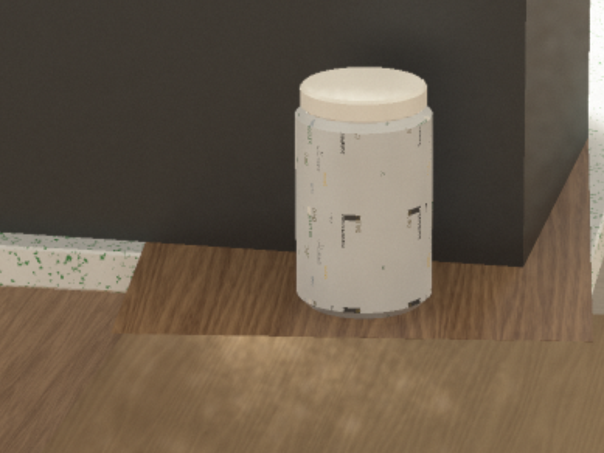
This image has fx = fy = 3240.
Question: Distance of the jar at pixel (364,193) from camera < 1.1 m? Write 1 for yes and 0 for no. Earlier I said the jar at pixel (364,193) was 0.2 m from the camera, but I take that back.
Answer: 0

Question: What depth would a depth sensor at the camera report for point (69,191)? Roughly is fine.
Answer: 2.2 m

